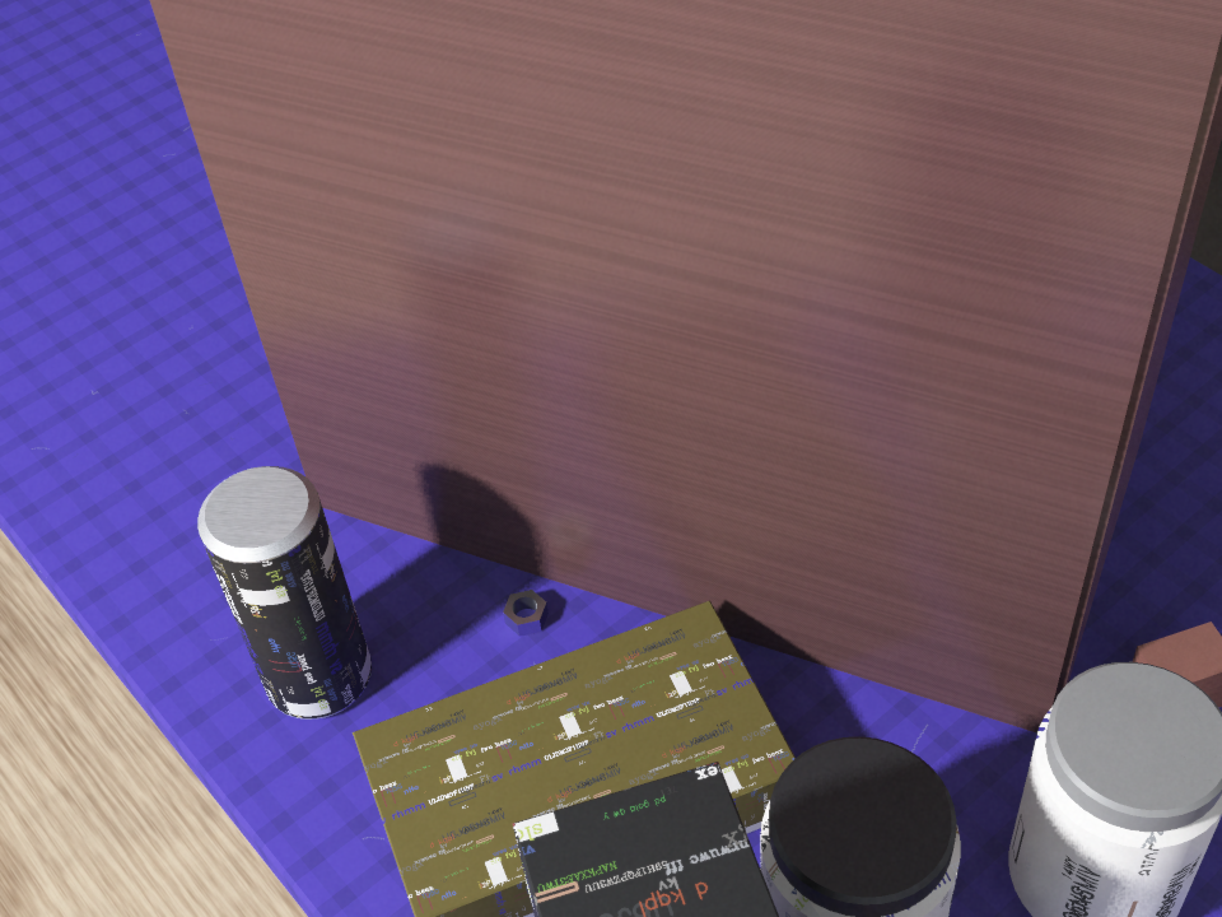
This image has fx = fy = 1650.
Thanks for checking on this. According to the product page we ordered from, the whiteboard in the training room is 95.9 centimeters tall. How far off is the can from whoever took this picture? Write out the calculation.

Actual size ~ 5.1 cm
Opposite edges: (232, 611), (343, 574)
Apparent size = sqrt((343 - 232)**2 + (611 - 574)**2) = 117 px
Distance from the camera = focal length * actual size / apparent size = 1650 * 5.1 / 117 = 71.9 cm
